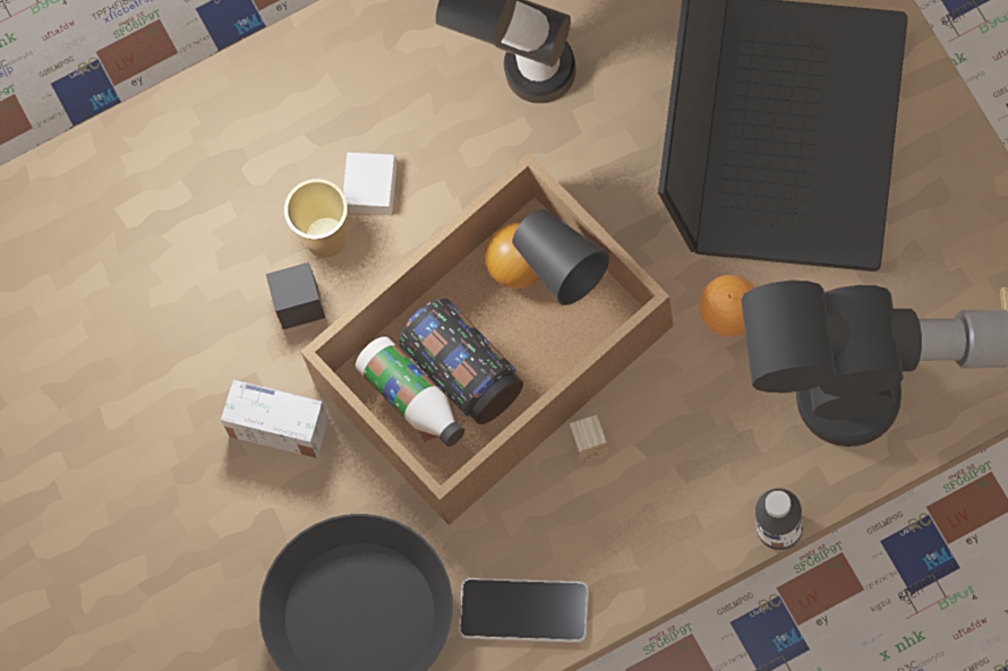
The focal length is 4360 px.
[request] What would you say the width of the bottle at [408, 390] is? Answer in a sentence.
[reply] It's about 0.2 feet across.
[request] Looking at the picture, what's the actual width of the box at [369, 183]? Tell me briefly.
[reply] Around 0.2 feet across.
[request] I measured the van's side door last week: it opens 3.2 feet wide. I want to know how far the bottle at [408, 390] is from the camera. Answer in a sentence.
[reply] The bottle at [408, 390] sits about 17.6 feet away.
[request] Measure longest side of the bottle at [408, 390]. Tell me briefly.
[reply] Roughly 0.5 feet.
